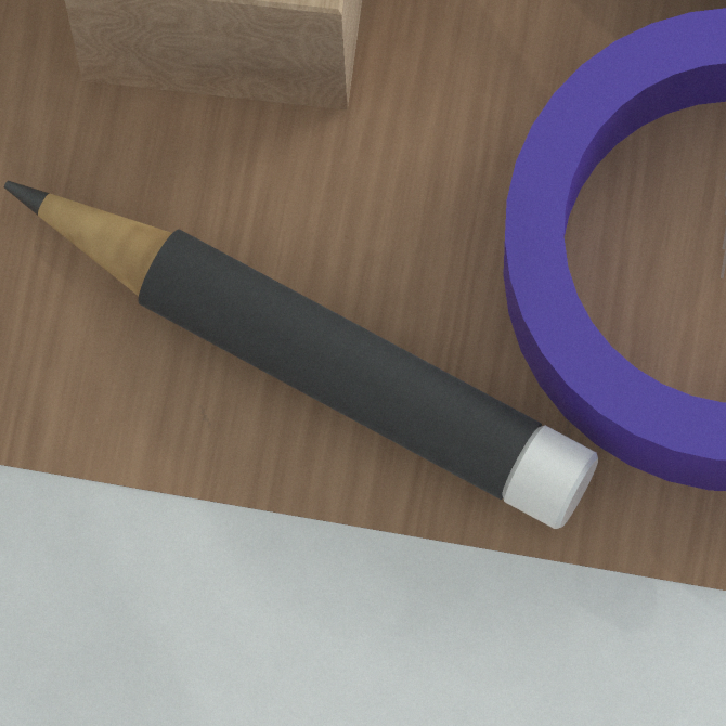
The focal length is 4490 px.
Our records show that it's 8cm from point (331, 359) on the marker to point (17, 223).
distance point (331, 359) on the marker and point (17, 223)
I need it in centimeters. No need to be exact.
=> 8cm
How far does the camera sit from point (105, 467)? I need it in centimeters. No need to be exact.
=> around 96cm
